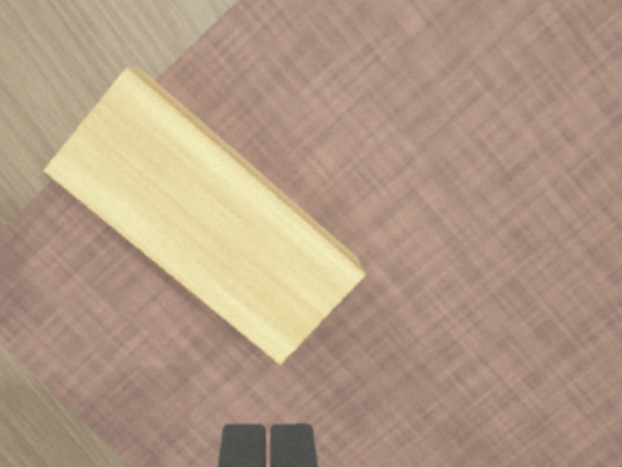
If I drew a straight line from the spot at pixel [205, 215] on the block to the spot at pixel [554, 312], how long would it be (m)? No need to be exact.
around 0.12 meters
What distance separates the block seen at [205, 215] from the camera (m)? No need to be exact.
around 0.2 meters
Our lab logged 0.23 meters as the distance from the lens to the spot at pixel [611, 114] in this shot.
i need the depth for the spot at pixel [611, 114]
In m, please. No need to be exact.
0.23 meters
